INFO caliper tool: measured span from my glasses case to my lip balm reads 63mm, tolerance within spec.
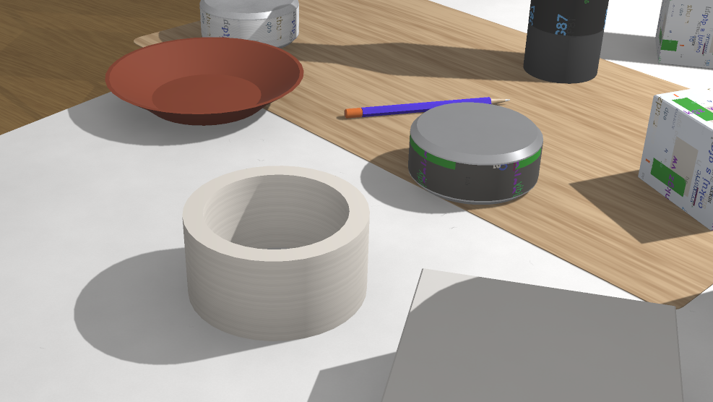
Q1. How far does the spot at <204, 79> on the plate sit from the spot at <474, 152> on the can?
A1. 261mm or so.

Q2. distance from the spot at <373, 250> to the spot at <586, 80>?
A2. Close to 307mm.

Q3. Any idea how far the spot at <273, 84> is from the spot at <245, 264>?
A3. I get 299mm.

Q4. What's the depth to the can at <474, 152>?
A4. 596mm, roughly.

